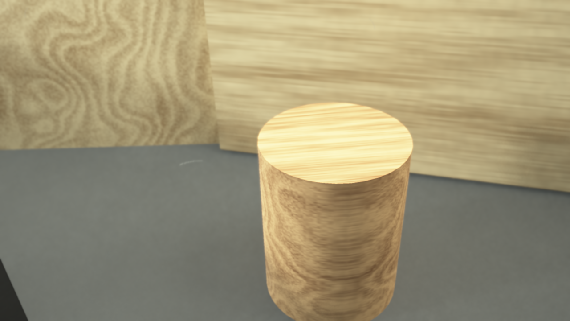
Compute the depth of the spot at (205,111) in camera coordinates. 30.6 cm
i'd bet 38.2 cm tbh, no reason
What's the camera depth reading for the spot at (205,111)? 30.6 cm
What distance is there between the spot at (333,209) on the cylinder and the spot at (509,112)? 12.9 cm
